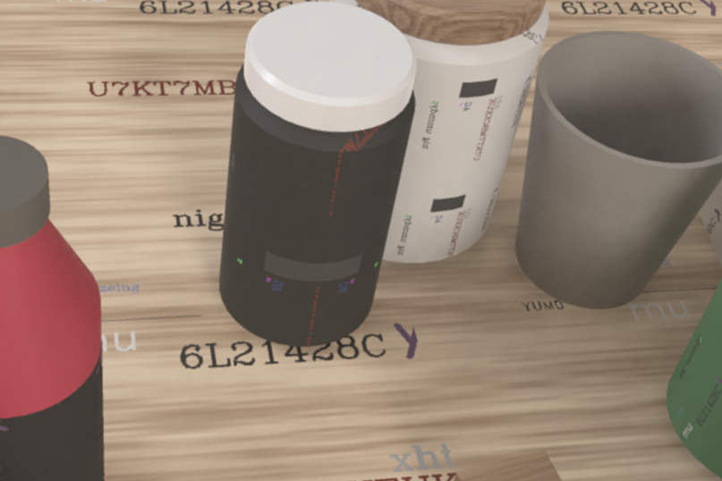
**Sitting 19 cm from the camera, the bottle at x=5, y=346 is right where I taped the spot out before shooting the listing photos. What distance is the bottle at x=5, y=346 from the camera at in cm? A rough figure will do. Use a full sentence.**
The depth of the bottle at x=5, y=346 is 19 cm.

